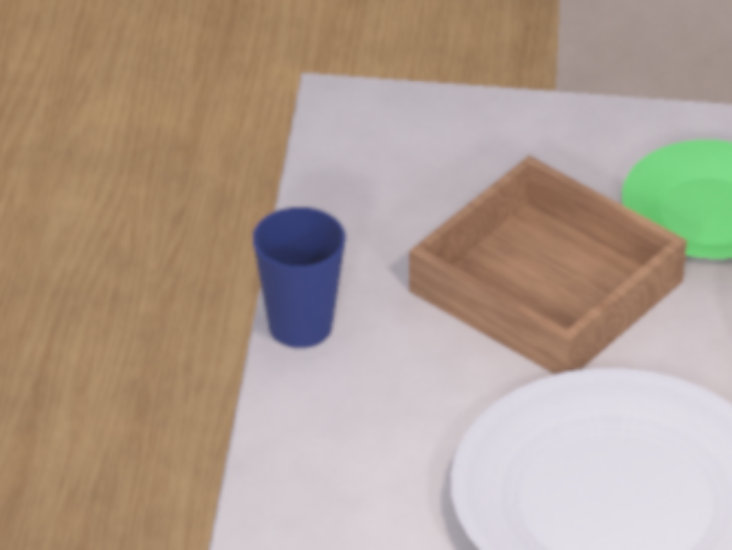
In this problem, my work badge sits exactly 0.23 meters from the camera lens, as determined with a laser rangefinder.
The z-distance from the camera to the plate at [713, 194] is 3.16 meters.
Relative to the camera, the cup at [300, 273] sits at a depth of 2.96 meters.
